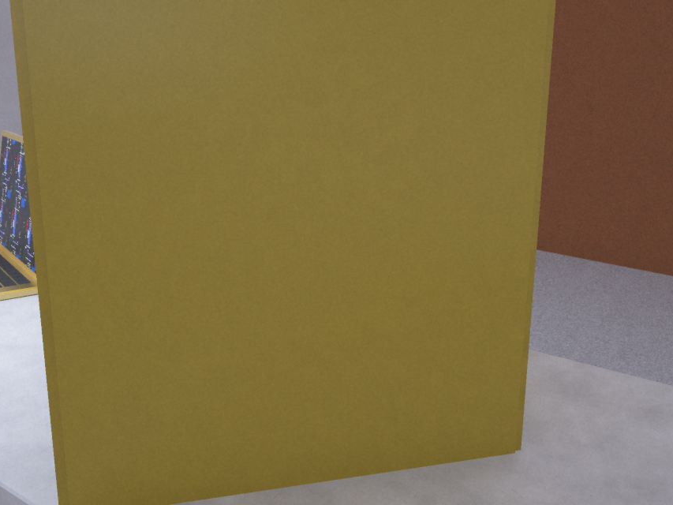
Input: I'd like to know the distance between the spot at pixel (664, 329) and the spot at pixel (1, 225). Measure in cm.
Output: about 279.9 cm
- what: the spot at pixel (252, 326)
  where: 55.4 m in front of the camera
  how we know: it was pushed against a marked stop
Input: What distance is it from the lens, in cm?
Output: That 55.4 m doesn't fit this picture. I'd estimate 55.4 cm.
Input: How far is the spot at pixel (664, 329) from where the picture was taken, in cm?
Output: about 322.6 cm
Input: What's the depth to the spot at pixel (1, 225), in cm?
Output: about 125.2 cm
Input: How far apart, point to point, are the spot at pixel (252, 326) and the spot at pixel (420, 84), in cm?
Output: about 21.3 cm
